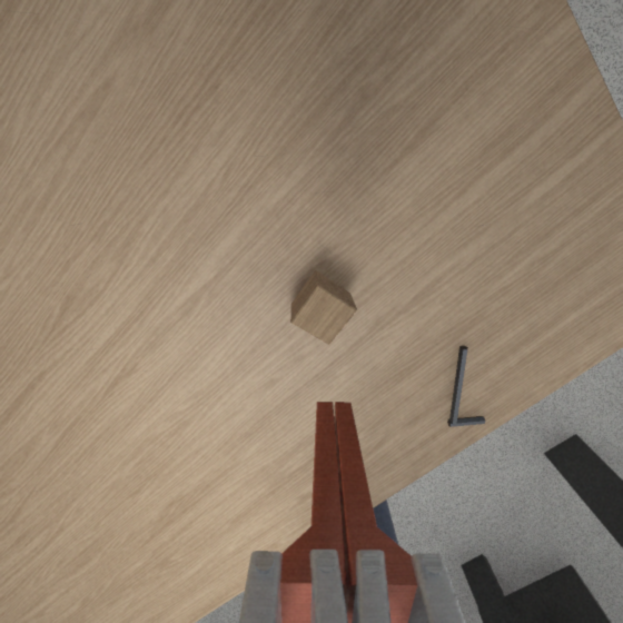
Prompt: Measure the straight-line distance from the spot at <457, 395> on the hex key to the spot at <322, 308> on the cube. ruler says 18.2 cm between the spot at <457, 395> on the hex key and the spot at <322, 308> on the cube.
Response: It's 18.2 cm.

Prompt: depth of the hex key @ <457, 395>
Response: The depth is 33.5 cm.

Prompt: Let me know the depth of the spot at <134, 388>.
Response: The depth is 32.1 cm.

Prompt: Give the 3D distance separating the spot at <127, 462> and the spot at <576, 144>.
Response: I get 50.1 cm.

